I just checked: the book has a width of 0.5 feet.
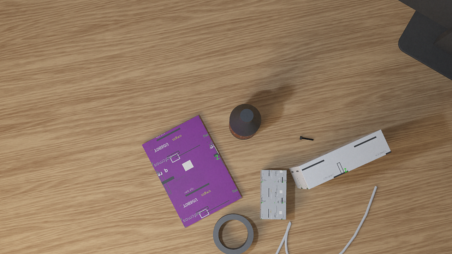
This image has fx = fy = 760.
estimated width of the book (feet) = 0.5
